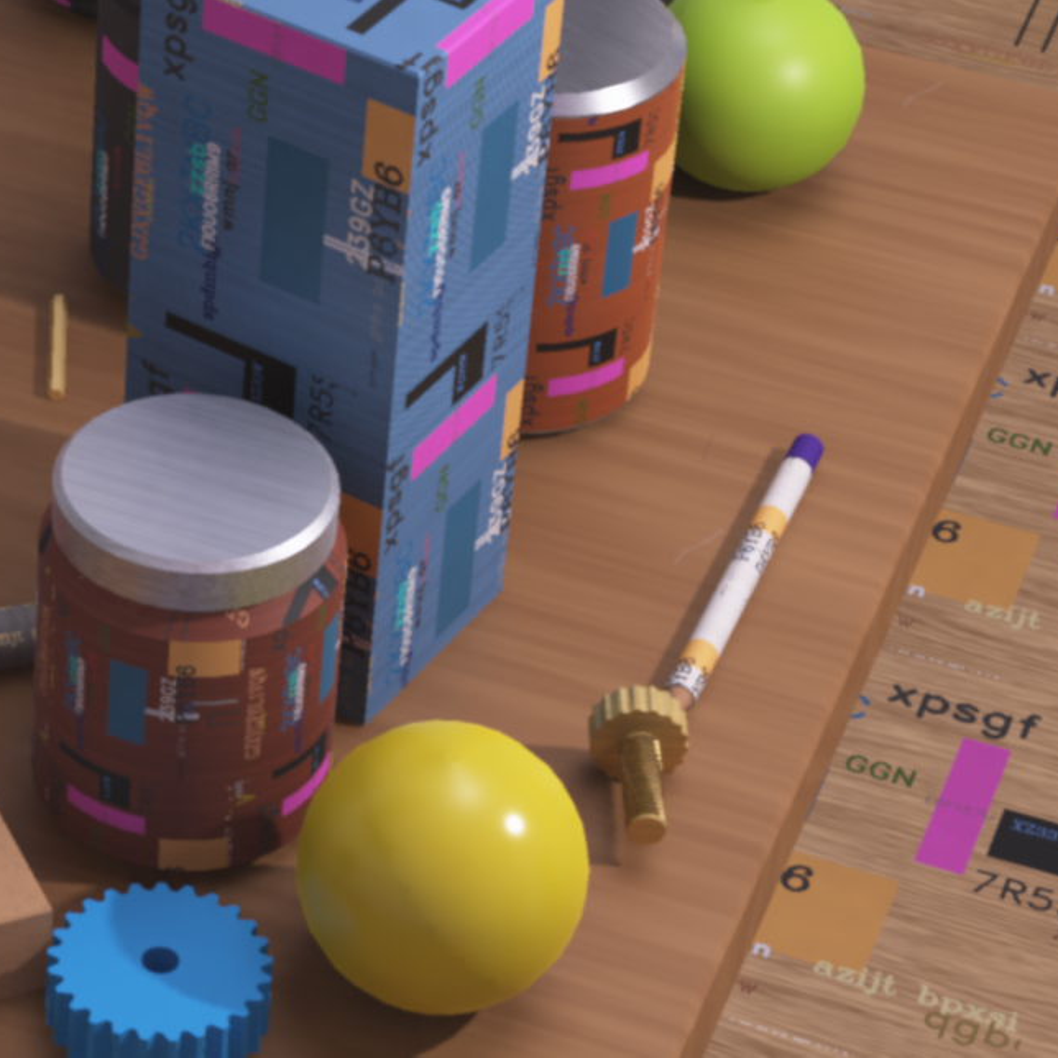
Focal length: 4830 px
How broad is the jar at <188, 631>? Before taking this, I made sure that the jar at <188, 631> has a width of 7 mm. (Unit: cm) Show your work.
7 mm can't be right, so I'll go by the picture.
Depth ~ 112.4 cm
Endpoints: (36, 627), (338, 638)
Size in the image = sqrt((338 - 36)**2 + (638 - 627)**2) = 302 px
True size = depth * size in the image / focal length = 112.4 * 302 / 4830 = 7.0 cm
